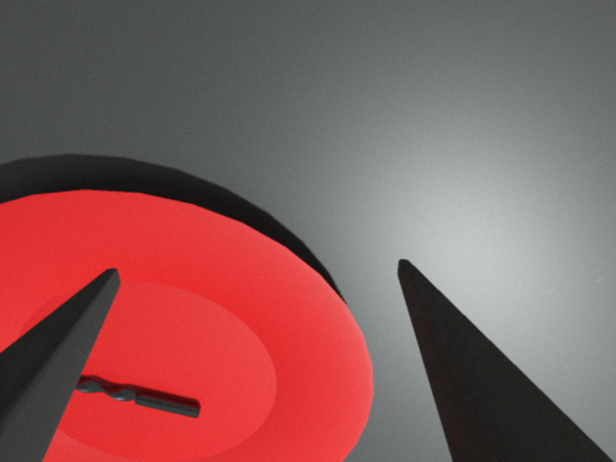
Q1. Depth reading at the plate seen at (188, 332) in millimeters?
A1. 225 mm

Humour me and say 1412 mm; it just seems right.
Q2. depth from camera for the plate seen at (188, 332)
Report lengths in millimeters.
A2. 225 mm

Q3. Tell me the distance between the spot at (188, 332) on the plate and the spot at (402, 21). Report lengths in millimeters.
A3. 168 mm

